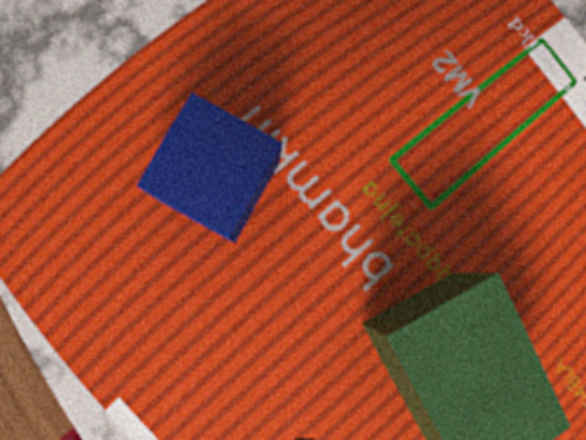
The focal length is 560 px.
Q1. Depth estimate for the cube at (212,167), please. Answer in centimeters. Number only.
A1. 22.3

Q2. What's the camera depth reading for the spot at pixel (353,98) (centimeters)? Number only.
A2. 27.3

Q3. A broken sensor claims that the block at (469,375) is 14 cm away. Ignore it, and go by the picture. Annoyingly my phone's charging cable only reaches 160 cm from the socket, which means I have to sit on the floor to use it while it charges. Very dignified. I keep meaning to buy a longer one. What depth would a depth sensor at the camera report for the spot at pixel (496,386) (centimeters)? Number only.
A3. 20.7

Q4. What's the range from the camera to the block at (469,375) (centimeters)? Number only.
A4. 20.7

